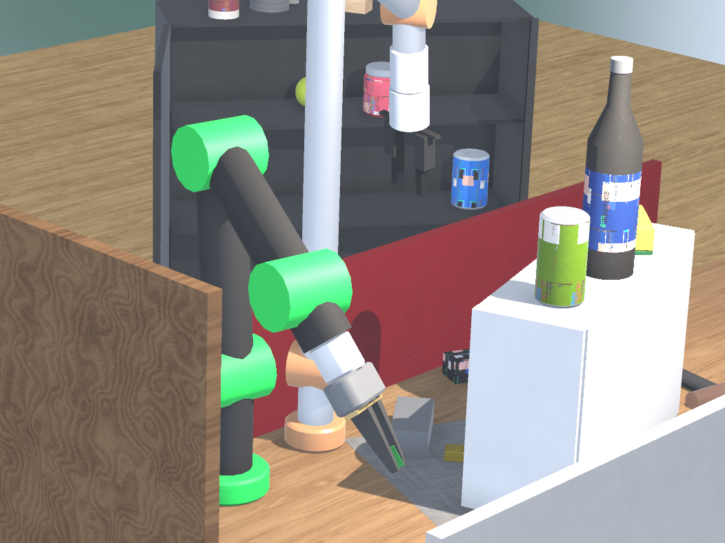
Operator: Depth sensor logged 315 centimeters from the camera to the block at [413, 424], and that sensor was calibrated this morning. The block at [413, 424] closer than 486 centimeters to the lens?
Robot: Yep
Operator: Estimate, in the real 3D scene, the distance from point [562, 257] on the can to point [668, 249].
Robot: About 32 centimeters
